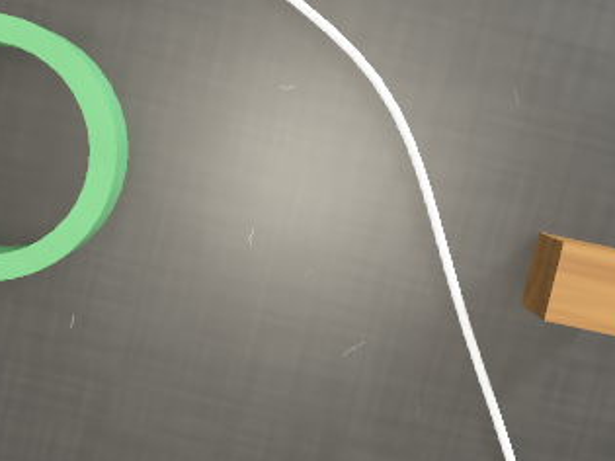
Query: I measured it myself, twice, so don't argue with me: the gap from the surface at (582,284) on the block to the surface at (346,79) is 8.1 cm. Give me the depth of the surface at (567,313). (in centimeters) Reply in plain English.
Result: 22.3 cm.
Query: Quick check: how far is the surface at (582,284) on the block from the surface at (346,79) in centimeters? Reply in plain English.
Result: 8.1 cm, as you mentioned.
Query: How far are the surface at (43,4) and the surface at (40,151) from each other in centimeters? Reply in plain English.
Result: It comes to 3.9 cm.
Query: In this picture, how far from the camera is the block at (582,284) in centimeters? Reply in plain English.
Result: The depth is 22.2 cm.
